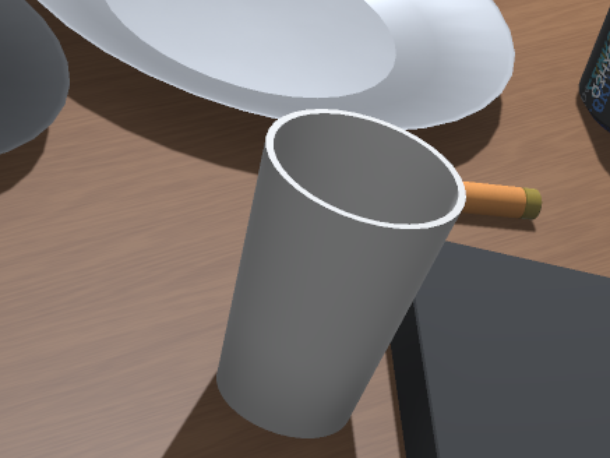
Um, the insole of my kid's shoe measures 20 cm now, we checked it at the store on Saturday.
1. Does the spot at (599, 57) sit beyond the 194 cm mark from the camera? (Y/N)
N
